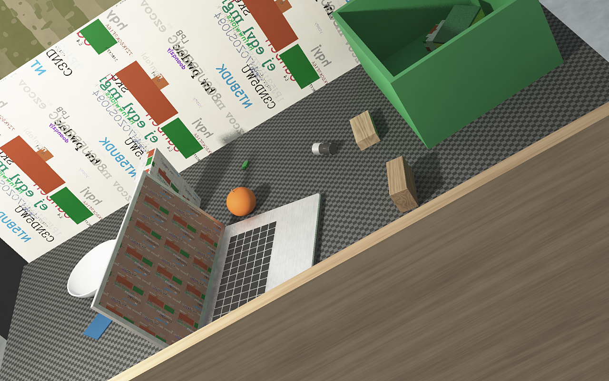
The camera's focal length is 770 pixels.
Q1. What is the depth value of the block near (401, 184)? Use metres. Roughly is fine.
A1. 1.36

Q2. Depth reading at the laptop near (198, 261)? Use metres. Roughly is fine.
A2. 1.51

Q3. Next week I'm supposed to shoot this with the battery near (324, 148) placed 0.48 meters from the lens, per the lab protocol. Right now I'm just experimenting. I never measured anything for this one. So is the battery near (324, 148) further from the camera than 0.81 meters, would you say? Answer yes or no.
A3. yes

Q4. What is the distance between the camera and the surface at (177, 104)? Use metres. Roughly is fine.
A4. 1.88

